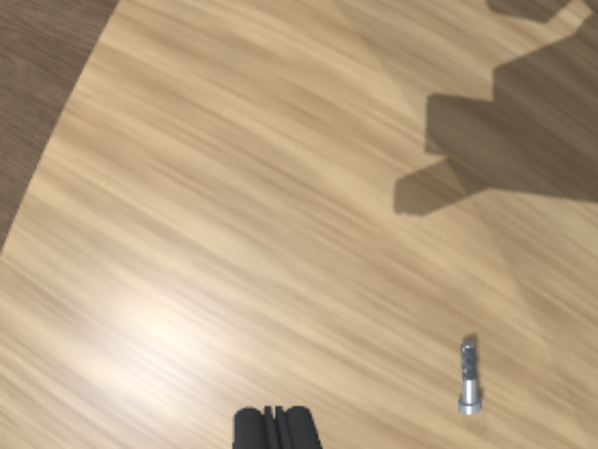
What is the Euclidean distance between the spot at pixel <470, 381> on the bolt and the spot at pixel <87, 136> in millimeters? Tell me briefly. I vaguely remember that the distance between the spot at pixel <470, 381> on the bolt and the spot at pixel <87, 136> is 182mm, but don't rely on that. Just about 177mm.
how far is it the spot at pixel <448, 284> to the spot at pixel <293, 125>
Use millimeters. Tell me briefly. My estimate is 82mm.
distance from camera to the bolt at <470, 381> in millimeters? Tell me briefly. The depth is 177mm.
